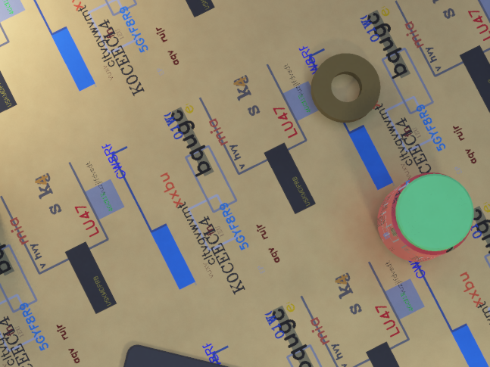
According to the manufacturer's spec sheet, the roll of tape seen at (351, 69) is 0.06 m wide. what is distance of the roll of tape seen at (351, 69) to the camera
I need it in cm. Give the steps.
Actual size = 6.0 cm (given)
Edge pixels: (319, 68), (372, 108)
Apparent size = √((372 − 319)² + (108 − 68)²) = 66 px
Focal length ≈ 2270 px
Depth = focal length × actual size / apparent size = 2270 × 6.0 / 66 = 206.4 cm
